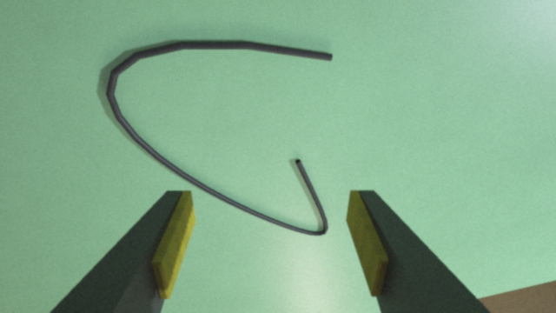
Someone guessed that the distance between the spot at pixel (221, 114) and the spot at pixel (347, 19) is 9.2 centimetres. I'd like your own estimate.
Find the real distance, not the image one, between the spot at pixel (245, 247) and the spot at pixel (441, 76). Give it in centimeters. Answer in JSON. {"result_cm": 19.5}
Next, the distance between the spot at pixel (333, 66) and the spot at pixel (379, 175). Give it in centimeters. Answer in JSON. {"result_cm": 9.8}
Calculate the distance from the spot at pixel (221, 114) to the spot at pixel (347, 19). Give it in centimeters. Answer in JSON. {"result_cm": 8.4}
